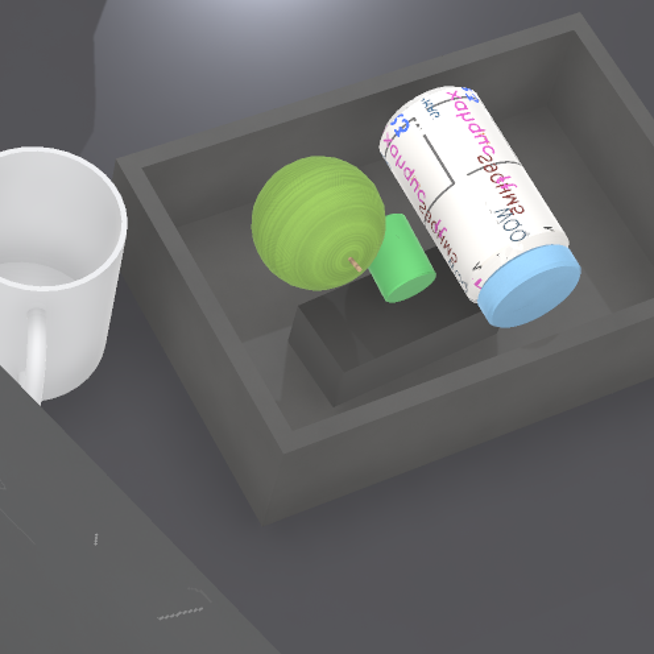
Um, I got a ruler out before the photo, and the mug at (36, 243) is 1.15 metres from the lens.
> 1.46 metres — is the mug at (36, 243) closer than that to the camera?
yes
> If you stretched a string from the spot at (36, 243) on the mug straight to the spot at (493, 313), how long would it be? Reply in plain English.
0.18 metres
